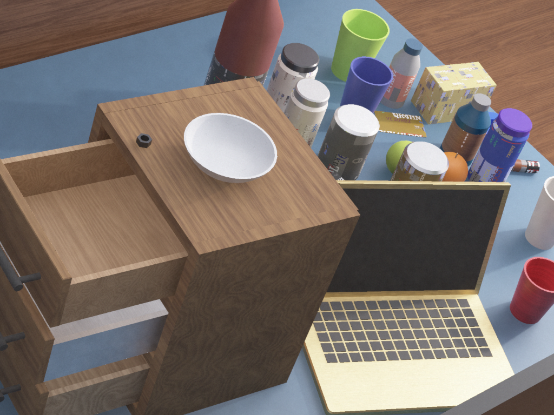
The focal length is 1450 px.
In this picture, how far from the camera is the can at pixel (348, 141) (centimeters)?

about 225 cm

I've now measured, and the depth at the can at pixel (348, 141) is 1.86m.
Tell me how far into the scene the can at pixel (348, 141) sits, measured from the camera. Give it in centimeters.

186 cm

